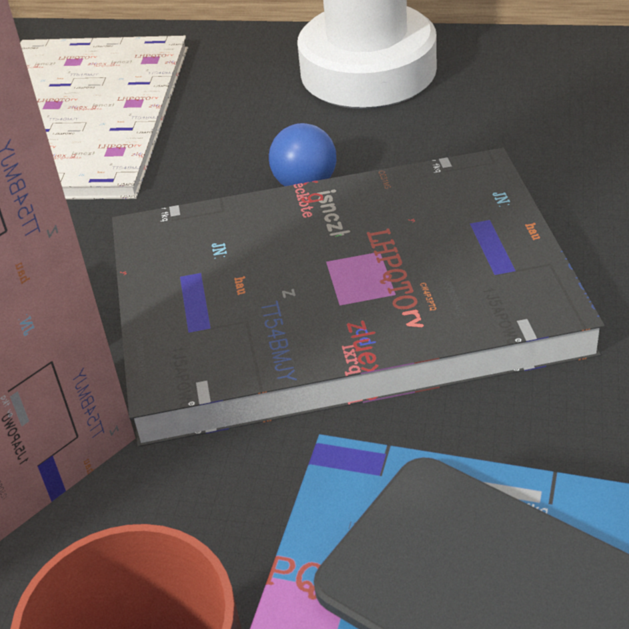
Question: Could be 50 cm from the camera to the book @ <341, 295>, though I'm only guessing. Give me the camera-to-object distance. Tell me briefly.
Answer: 60 cm or so.

